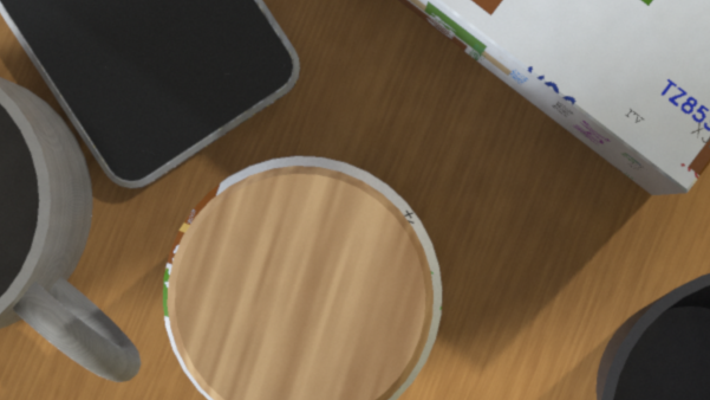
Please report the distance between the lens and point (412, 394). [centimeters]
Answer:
63.3
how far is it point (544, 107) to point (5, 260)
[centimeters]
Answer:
17.2
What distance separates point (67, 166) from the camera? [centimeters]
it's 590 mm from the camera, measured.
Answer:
59
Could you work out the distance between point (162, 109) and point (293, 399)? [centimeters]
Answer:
16.3
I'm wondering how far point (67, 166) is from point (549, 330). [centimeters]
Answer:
15.9
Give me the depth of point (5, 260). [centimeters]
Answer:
63.1
